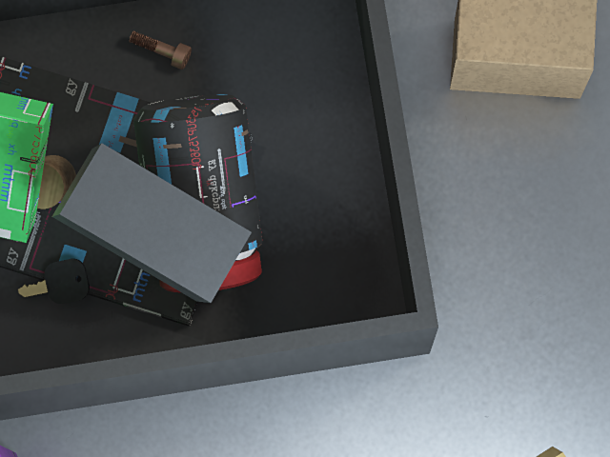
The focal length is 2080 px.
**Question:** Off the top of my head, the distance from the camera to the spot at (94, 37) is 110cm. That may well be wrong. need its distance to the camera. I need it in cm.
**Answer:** 131.3 centimetres

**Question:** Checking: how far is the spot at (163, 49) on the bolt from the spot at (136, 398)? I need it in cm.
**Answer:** 21.8 centimetres

